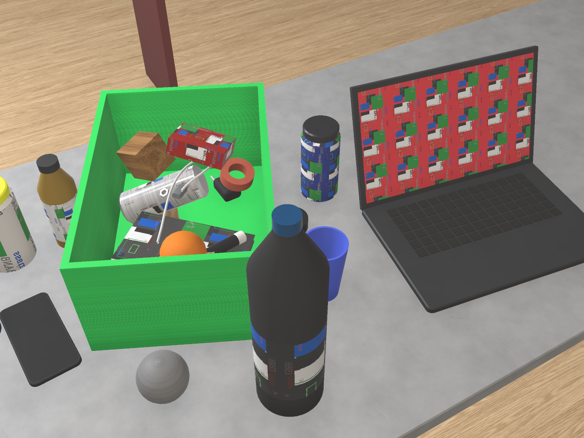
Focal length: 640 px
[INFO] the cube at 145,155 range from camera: 99 centimeters
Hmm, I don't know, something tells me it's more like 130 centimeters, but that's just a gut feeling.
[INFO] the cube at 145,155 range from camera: 99 centimeters
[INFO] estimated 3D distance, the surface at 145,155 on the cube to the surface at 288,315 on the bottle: 44 centimeters
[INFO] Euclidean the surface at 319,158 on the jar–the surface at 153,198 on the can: 26.7 centimeters
